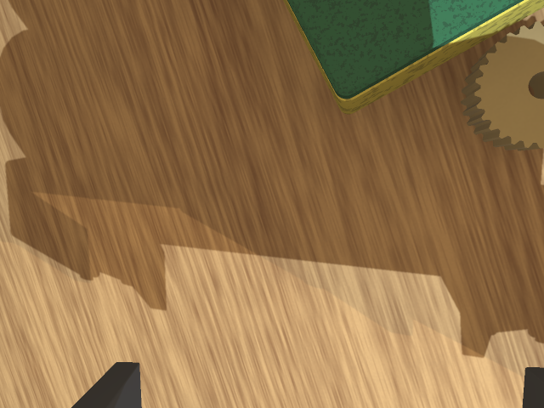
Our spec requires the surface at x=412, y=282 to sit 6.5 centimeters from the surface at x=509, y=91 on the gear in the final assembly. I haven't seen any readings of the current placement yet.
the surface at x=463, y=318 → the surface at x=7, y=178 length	16.9 centimeters
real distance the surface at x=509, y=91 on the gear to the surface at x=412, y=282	5.9 centimeters
